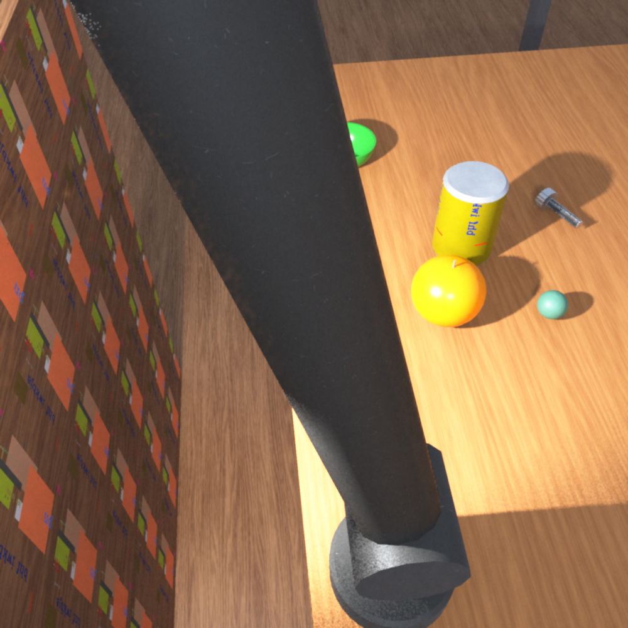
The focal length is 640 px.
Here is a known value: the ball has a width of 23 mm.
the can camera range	518 mm
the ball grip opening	23 mm
